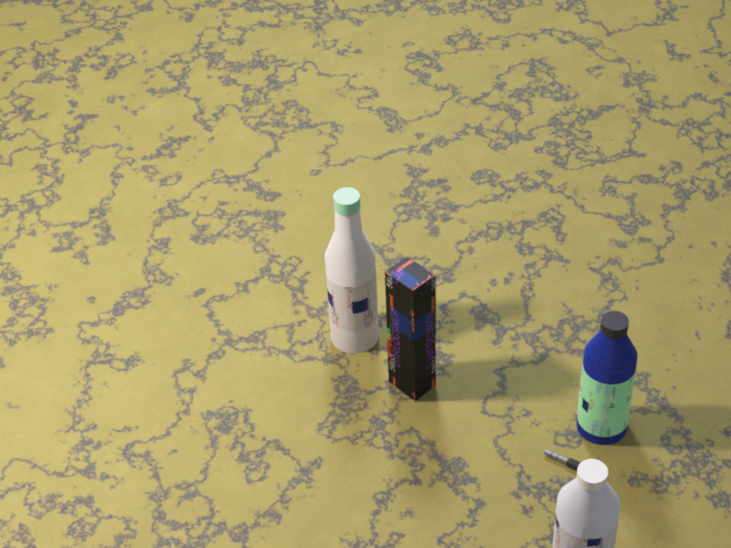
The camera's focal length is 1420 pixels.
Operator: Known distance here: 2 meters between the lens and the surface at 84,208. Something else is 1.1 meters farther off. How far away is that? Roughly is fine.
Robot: 3.1 meters.
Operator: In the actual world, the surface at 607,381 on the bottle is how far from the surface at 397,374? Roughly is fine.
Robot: 0.3 meters.
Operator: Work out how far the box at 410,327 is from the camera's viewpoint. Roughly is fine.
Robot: 1.6 meters.
